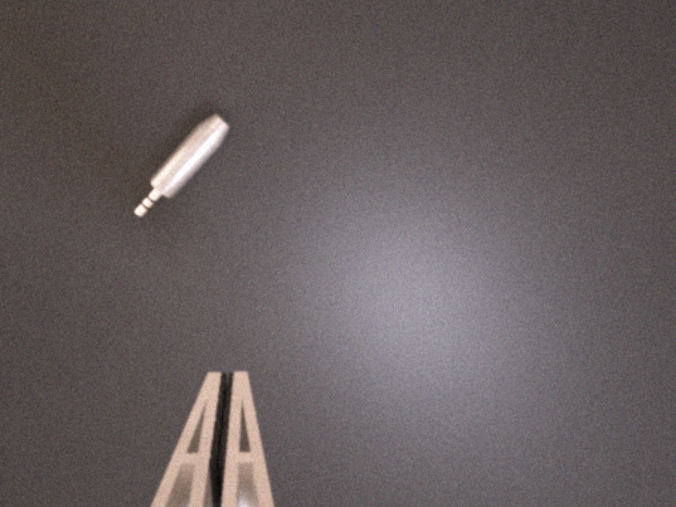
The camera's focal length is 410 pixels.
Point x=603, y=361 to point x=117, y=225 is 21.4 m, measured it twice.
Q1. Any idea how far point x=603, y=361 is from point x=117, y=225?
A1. I think there's been a mix-up: it looks like 21.4 centimeters, not 21.4 m.

